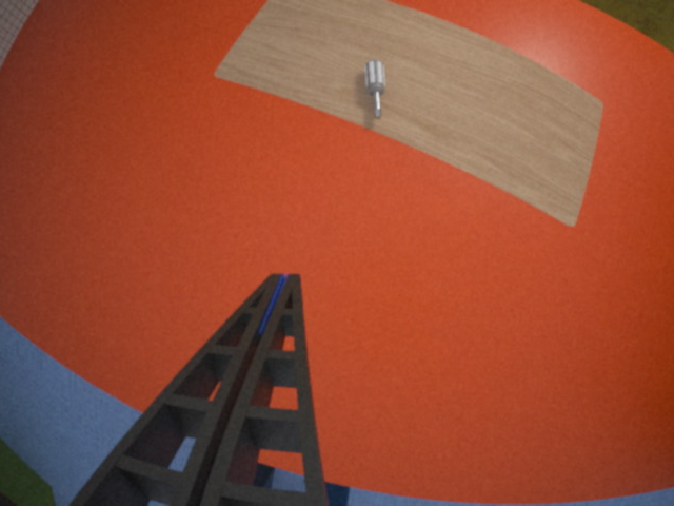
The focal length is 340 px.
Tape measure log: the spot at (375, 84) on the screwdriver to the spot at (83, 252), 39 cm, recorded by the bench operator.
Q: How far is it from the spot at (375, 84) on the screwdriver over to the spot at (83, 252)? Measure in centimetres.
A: 39 cm.
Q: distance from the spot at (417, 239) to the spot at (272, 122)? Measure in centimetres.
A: 19 cm.
